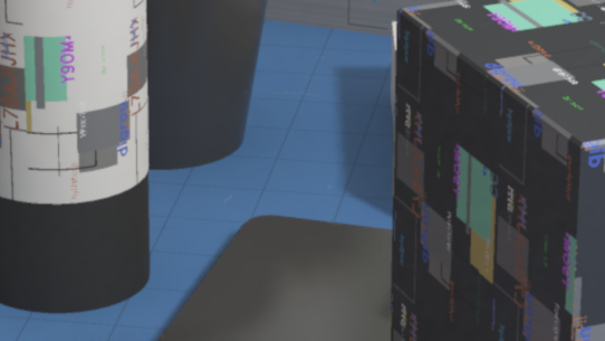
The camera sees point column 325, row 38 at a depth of 117.8 cm.
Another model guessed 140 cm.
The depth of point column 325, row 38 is 117.8 cm.
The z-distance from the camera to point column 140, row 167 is 93.8 cm.
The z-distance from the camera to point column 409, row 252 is 73.2 cm.
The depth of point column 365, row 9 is 118.1 cm.
